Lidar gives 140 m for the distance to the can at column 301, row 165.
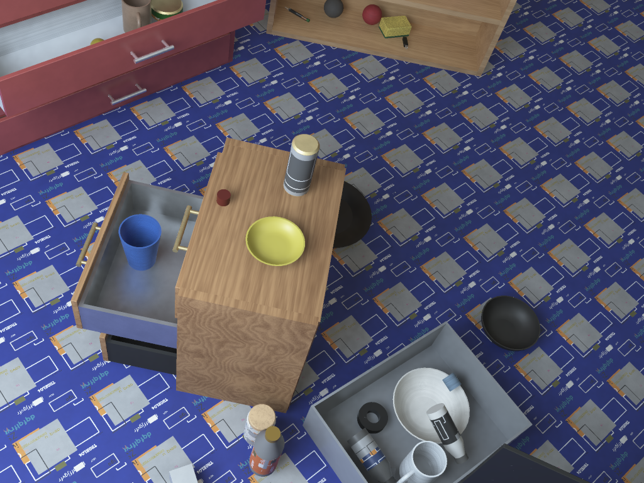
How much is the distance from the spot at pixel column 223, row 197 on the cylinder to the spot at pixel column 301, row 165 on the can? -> 16 cm.
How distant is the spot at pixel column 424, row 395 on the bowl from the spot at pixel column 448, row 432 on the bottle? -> 16 cm.
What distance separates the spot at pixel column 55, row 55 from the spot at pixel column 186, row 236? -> 56 cm.
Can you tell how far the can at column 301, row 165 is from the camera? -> That 140 m doesn't fit this picture. I'd estimate 136 cm.
